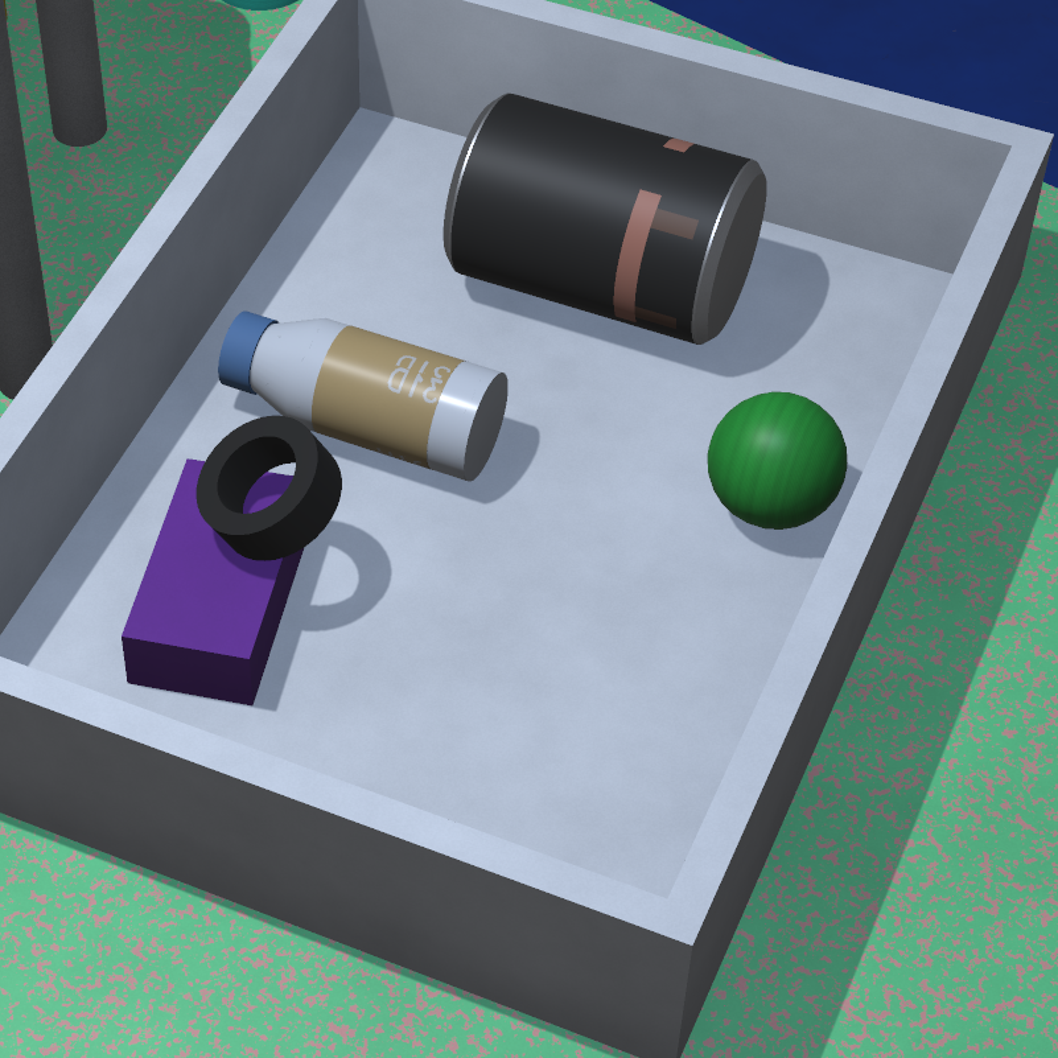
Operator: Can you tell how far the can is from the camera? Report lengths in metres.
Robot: 1.055
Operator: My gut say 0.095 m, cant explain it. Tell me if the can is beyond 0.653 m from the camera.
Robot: Yes.
